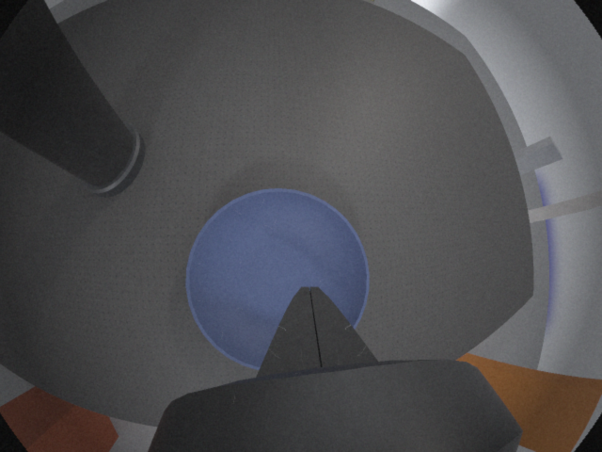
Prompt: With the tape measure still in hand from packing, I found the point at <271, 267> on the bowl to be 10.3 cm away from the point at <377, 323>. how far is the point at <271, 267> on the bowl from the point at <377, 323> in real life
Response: 10.3 cm

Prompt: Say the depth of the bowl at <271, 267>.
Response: about 15.1 cm

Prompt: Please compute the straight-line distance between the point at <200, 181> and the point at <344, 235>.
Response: about 11.2 cm

